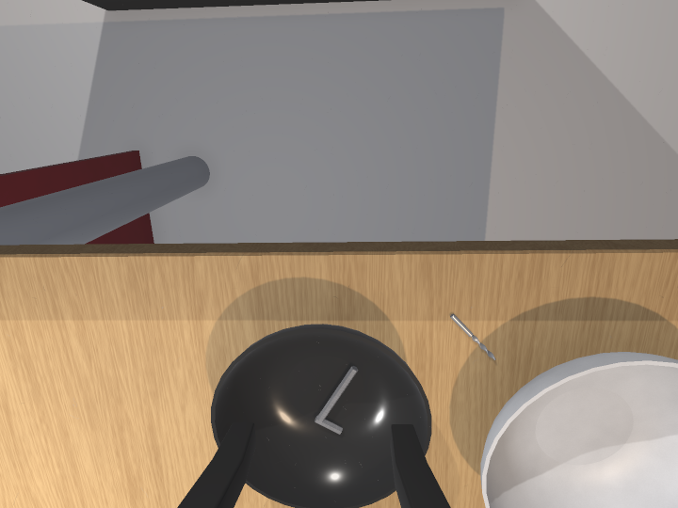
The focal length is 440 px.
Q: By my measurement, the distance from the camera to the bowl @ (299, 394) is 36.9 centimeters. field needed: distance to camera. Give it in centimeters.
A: 36.9 centimeters
